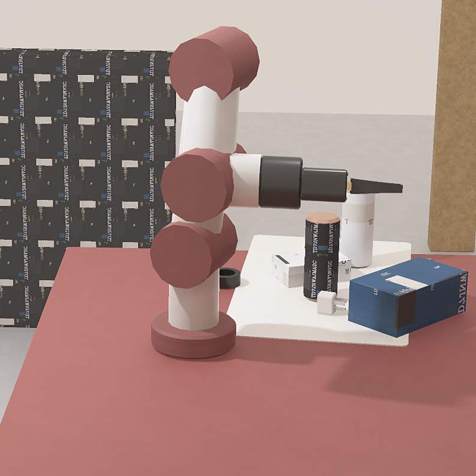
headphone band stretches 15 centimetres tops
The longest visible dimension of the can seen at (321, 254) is 12 centimetres.
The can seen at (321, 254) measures 5 centimetres across.
